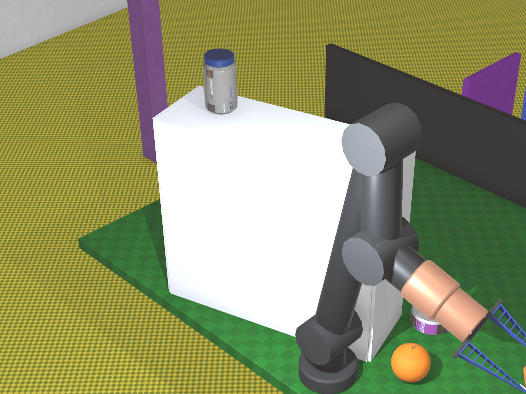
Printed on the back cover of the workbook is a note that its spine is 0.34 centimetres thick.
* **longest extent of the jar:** 12 centimetres
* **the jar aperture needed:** 6 centimetres
